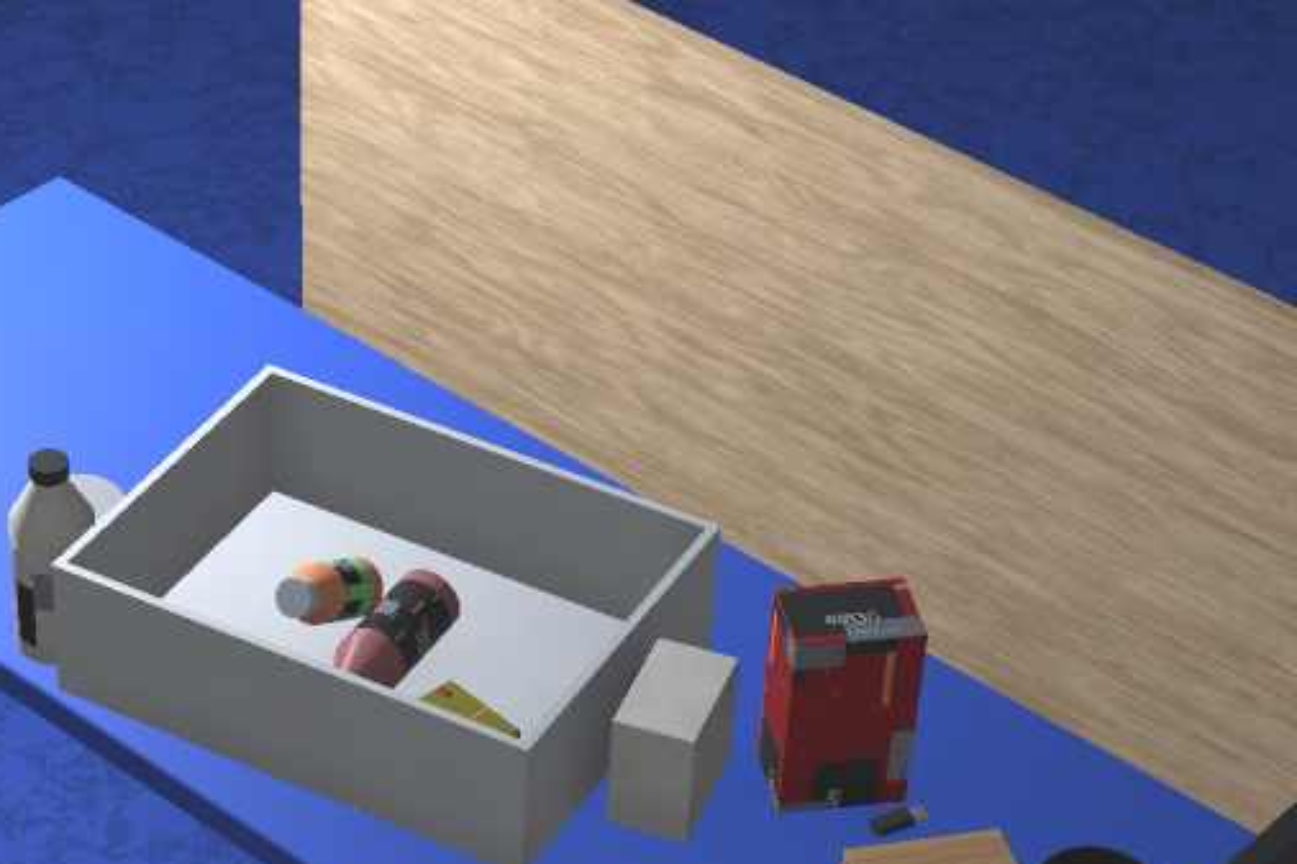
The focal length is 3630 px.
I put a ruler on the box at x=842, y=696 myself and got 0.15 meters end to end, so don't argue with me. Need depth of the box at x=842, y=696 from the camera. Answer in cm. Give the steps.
True span = 15.0 cm, as given
Opposite edges: (831, 806), (853, 581)
Span in pixels = √((853 - 831)² + (806 - 581)²) = 226 px
Distance from the camera = focal length × true span / span in pixels = 3630 × 15.0 / 226 = 240.9 cm
